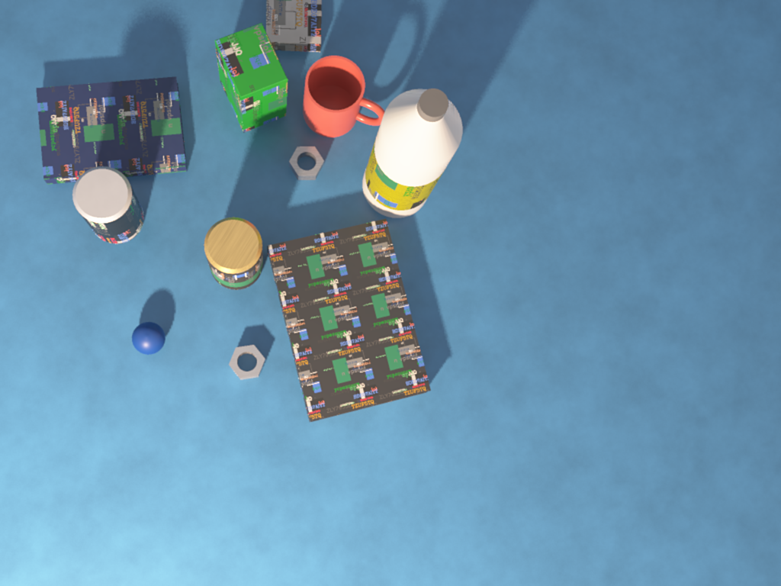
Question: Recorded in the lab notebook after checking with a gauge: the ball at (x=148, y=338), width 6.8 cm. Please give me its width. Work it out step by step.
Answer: Actual span ≈ 6.8 cm (as stated)
Answer: 6.8 cm
